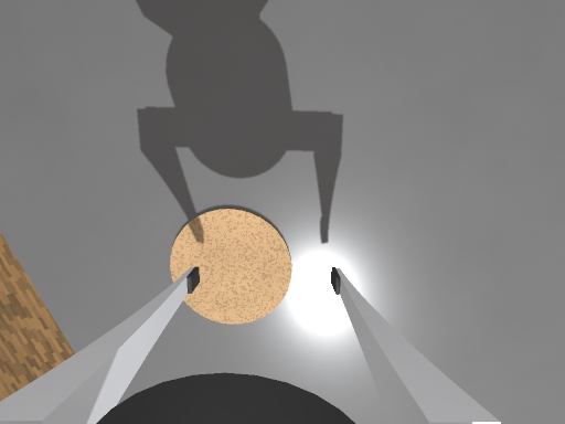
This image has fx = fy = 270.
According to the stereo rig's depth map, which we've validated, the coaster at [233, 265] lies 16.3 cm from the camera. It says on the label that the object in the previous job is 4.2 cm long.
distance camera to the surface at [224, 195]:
15.8 cm
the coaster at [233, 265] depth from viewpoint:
16.3 cm
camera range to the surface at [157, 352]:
18.1 cm
